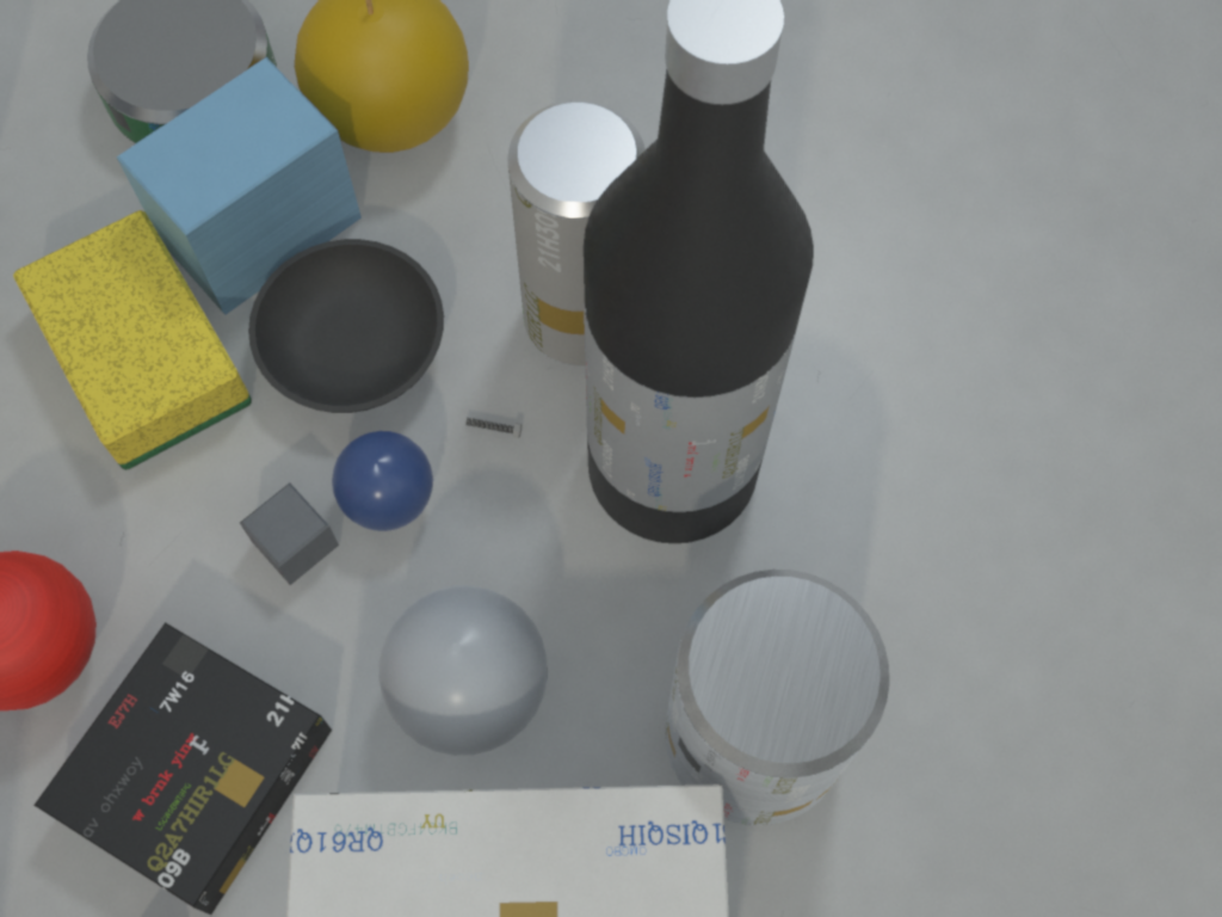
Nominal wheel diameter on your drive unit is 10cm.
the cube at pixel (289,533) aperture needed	3cm
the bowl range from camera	68cm
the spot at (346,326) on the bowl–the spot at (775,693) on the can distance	28cm
